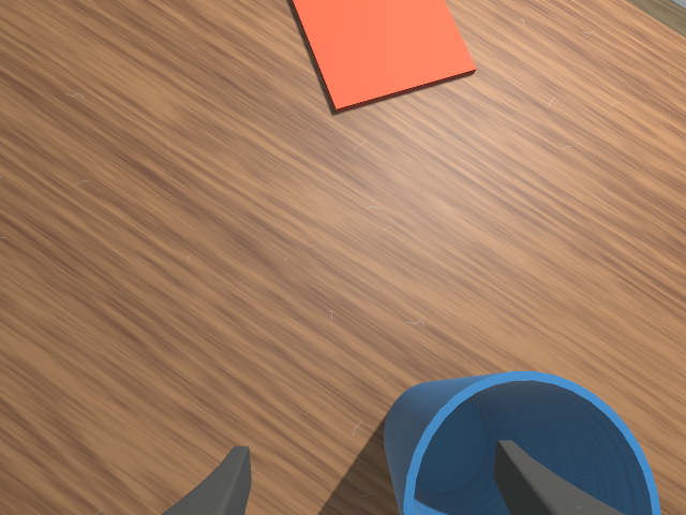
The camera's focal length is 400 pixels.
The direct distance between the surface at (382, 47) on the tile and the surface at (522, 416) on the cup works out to 231mm.
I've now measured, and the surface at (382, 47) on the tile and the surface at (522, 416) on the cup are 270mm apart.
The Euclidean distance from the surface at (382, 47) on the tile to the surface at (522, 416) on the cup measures 270mm.
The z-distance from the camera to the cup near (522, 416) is 213mm.
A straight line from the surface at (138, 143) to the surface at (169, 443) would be 199mm long.
